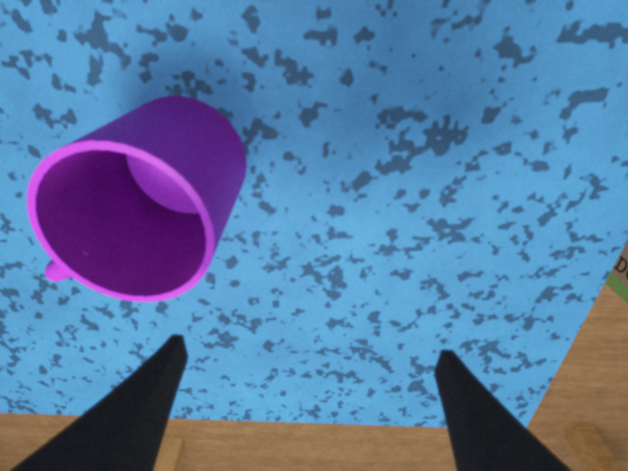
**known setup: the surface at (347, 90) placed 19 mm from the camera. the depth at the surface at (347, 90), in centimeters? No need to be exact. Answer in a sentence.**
About 19 cm, going by the photo. Is 19 mm a typo?

